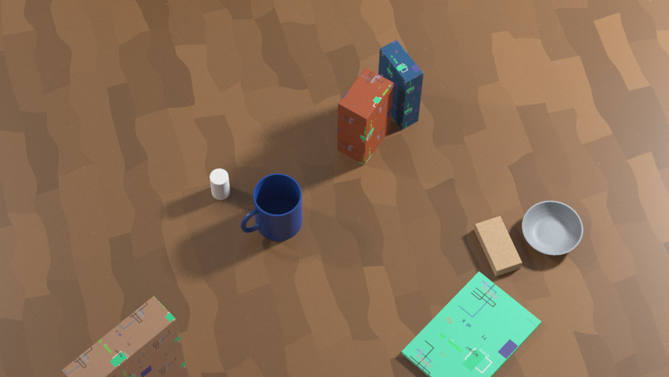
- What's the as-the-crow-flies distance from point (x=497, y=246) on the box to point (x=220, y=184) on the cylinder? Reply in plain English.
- I get 1.8 feet.
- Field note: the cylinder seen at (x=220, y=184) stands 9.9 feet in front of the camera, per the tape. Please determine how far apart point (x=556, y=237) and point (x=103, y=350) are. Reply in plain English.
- It comes to 3.2 feet.
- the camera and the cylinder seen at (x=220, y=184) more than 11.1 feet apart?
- No
